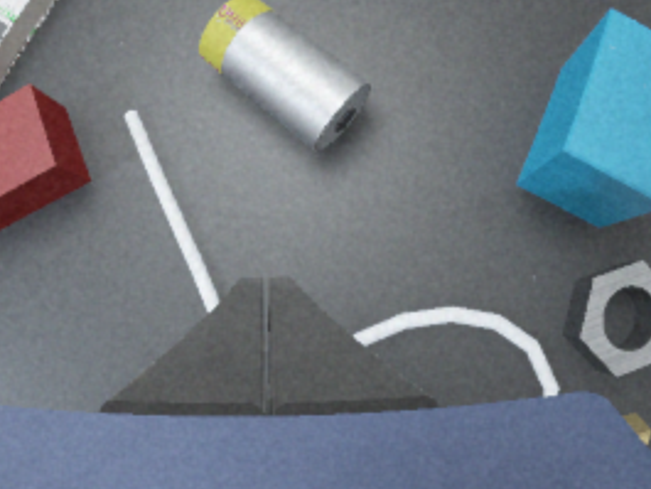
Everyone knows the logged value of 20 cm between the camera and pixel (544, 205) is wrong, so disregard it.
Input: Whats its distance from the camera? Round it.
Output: 23 cm
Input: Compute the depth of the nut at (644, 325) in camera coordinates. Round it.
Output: 21 cm
